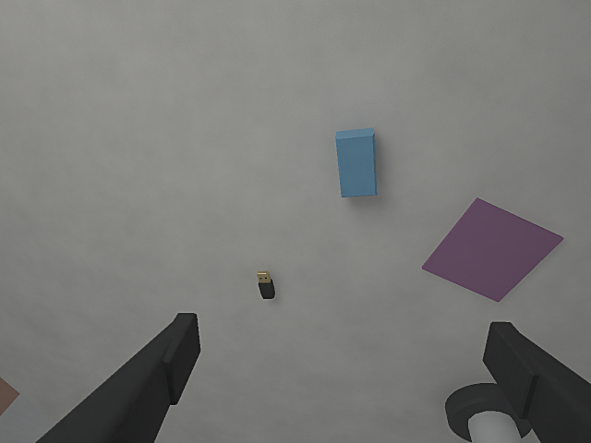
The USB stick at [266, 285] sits 0.361m from the camera.
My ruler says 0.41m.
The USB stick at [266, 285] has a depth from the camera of 0.41m.
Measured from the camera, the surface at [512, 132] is 0.298m away.
